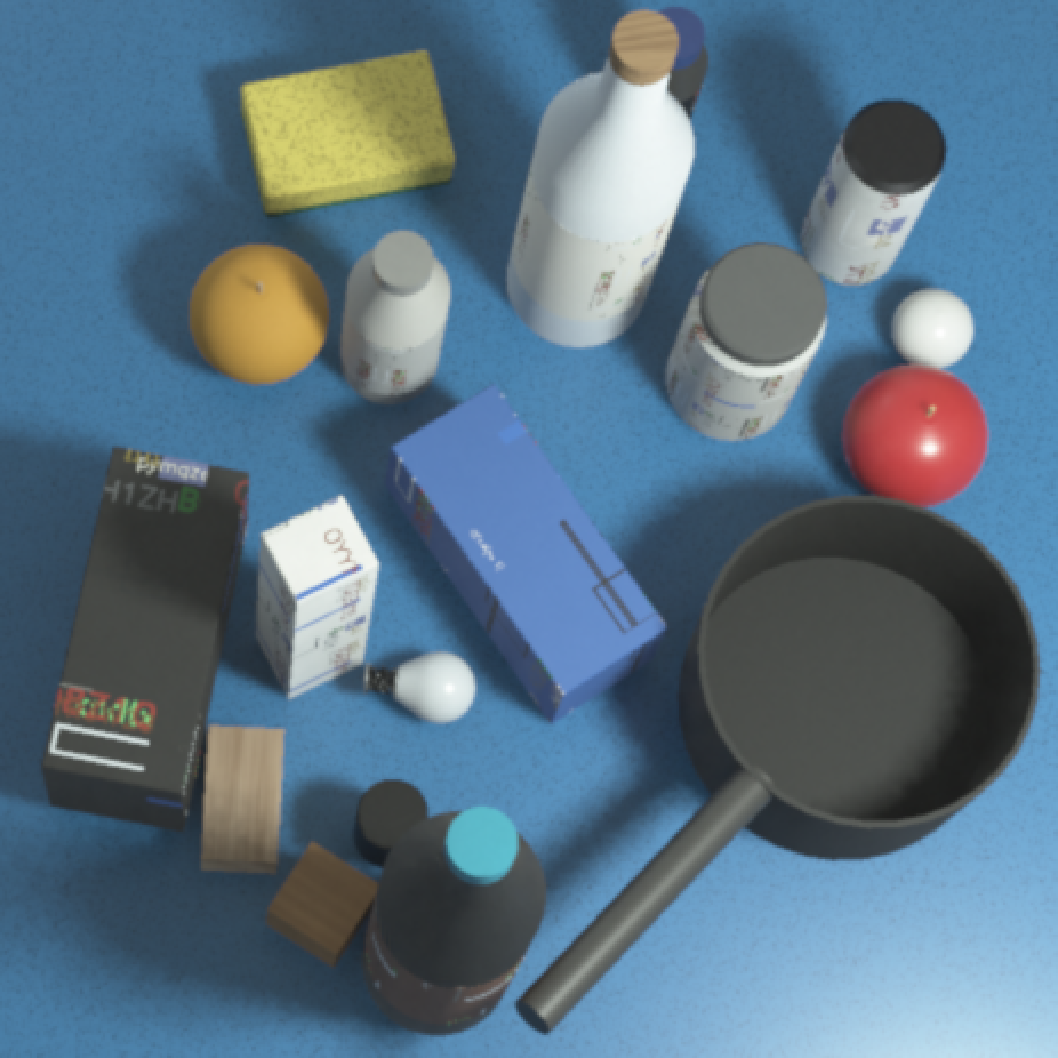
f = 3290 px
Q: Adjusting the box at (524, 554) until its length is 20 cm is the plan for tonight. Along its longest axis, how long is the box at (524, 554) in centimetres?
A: The overall length of the box at (524, 554) works out to 16 centimetres.
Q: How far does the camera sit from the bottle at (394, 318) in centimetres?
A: The camera sees the bottle at (394, 318) at a depth of 165 centimetres.
